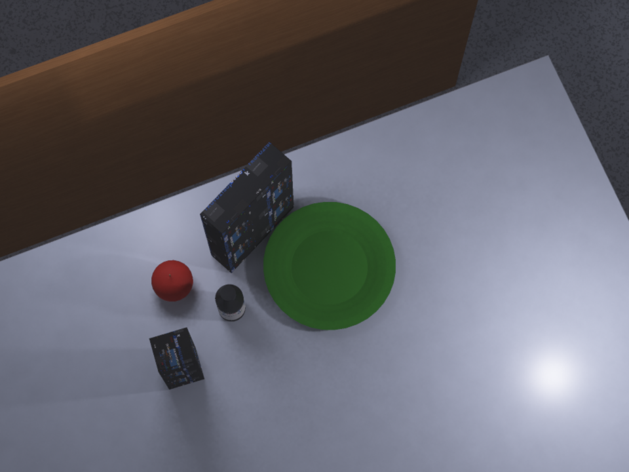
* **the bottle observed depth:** 2.6 m
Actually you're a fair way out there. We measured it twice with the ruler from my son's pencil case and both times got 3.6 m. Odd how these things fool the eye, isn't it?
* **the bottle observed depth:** 3.6 m
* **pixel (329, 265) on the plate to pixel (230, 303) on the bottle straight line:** 0.34 m
